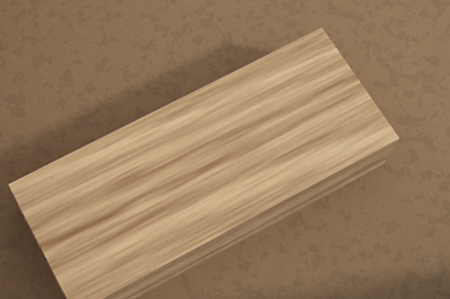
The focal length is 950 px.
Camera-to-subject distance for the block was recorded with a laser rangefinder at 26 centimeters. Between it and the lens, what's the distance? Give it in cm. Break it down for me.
Distance from the camera = 26.0 cm, as given
So the depth is 26.0 cm.
